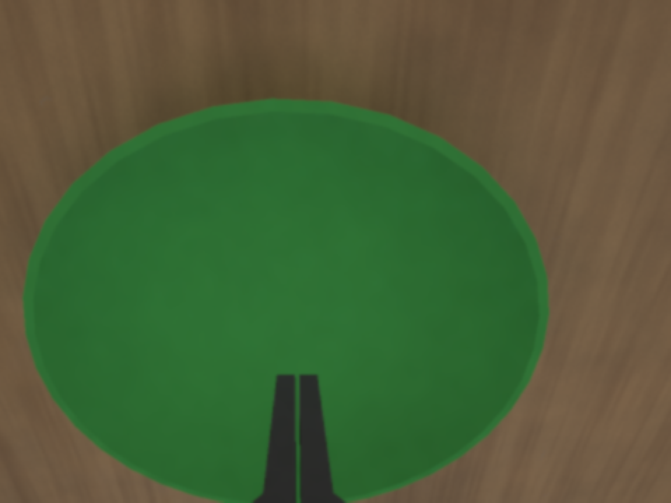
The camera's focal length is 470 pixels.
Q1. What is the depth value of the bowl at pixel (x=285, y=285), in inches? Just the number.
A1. 6.7

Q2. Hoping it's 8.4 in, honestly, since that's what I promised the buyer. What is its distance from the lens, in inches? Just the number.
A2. 6.7

